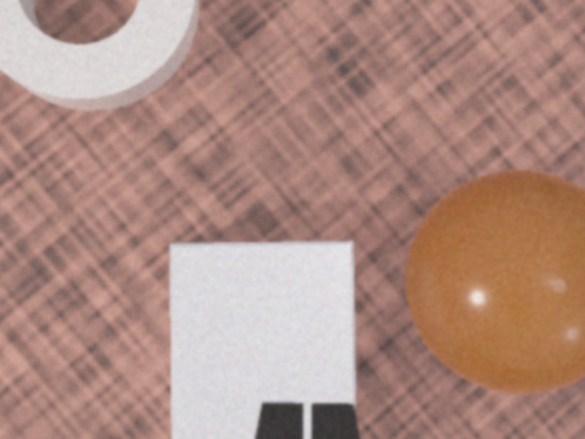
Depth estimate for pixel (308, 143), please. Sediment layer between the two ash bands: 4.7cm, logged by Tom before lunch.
24cm

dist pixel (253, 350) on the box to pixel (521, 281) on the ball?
6.8cm

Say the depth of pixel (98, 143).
23.6cm

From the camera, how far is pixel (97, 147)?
23.6cm

